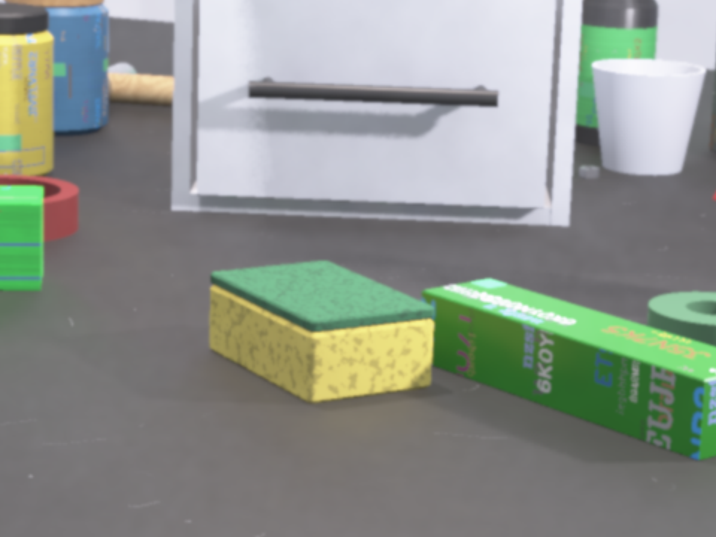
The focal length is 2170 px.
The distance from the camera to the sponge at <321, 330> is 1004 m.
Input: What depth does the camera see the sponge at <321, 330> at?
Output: I think there's been a mix-up: it looks like 1004 millimeters, not 1004 m.
